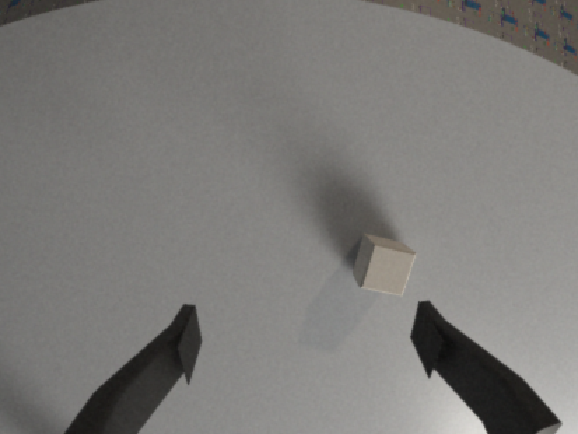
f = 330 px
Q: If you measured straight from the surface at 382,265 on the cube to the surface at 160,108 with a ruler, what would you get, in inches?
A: 7.1 inches.
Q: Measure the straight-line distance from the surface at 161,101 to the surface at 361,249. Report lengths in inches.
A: 6.7 inches.
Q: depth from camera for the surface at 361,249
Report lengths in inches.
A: 8.5 inches.
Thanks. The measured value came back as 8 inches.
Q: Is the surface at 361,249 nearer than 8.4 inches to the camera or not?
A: Yes.
